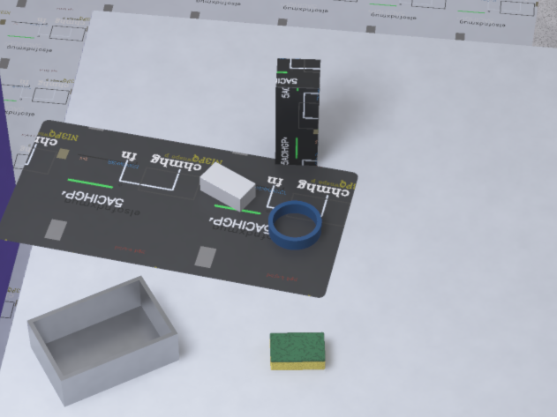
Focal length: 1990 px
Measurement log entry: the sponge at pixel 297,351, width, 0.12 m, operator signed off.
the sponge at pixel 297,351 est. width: 0.12 m
